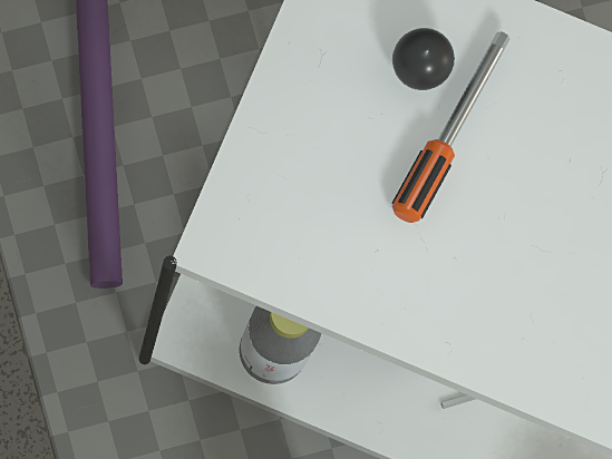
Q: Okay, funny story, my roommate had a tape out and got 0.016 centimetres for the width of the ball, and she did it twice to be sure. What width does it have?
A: About 4 centimetres, going by the photo. Is 0.016 centimetres a typo?
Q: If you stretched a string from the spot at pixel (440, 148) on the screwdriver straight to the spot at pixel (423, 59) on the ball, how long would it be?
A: About 6 centimetres
